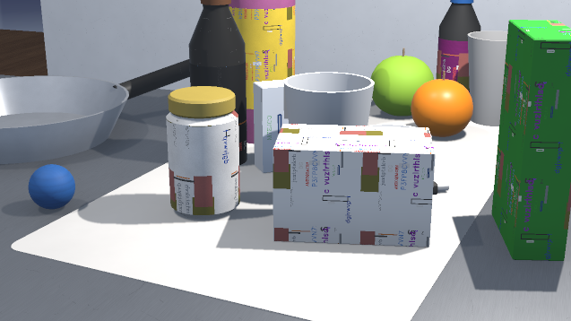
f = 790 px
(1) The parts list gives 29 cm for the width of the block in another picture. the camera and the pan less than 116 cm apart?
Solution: yes
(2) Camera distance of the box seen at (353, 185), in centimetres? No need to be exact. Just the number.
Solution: 62
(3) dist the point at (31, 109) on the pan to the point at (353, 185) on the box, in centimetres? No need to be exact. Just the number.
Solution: 54
